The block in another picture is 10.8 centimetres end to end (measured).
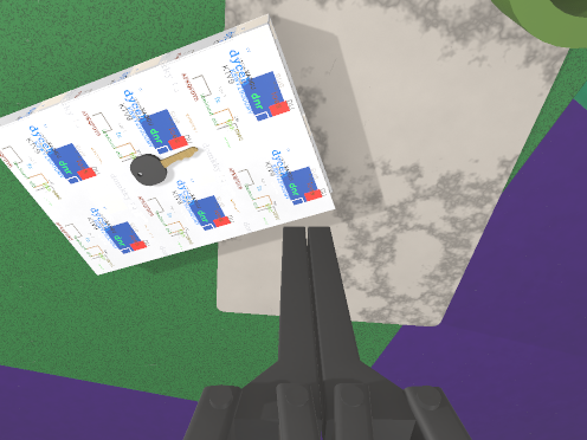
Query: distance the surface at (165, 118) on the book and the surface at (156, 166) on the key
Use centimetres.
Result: Around 4.1 centimetres
